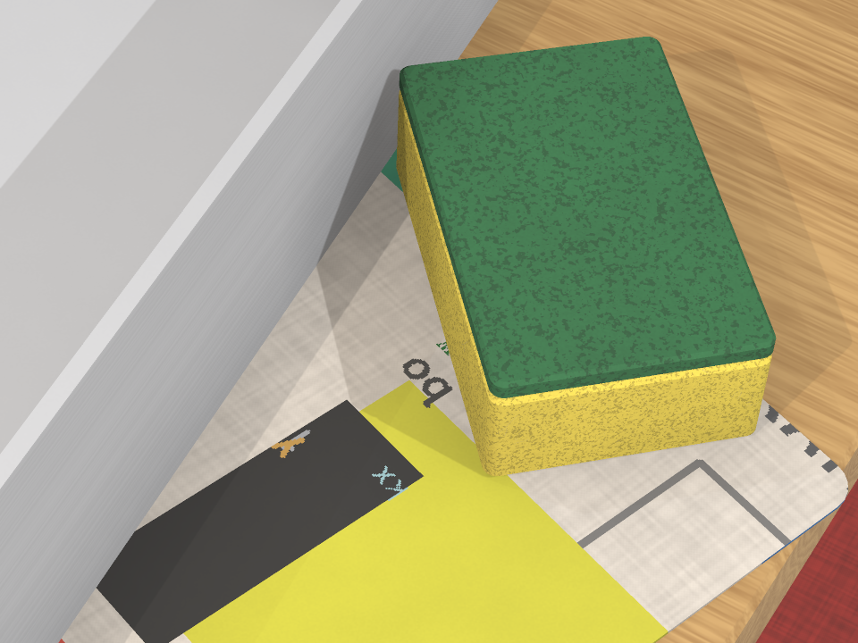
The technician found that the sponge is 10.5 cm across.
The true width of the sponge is 10.5 cm.
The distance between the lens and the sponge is 80.8 cm.
